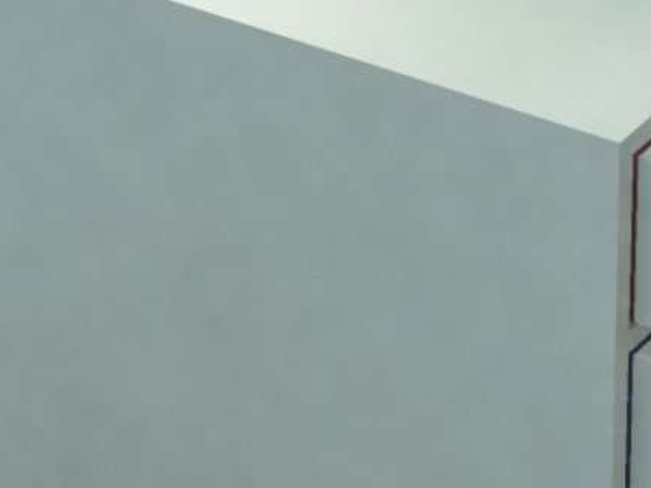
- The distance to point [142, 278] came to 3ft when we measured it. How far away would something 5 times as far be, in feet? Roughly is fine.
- 15ft
